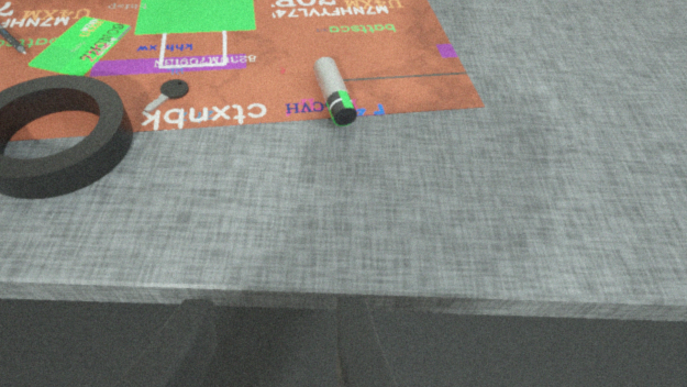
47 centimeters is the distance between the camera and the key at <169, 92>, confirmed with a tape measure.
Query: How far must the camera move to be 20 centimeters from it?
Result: 27 centimeters
